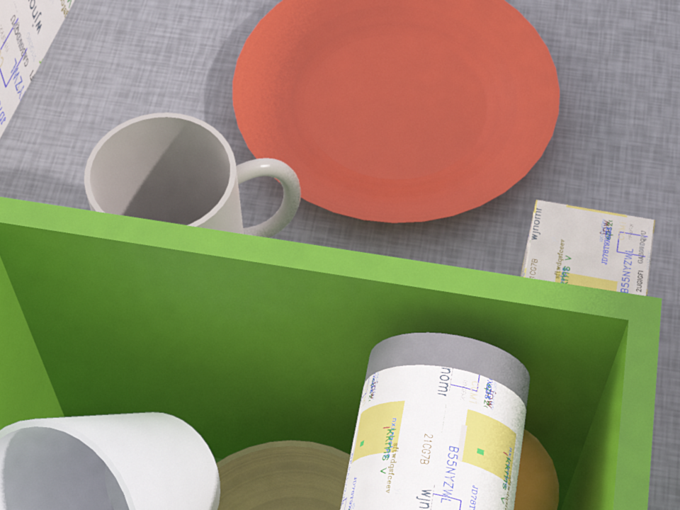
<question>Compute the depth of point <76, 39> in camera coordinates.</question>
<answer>36.7 inches</answer>
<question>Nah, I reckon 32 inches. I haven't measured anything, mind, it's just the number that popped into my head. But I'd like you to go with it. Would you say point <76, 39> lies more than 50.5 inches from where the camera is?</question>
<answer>no</answer>
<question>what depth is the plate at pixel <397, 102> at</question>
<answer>35.3 inches</answer>
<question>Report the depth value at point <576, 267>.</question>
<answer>29.5 inches</answer>
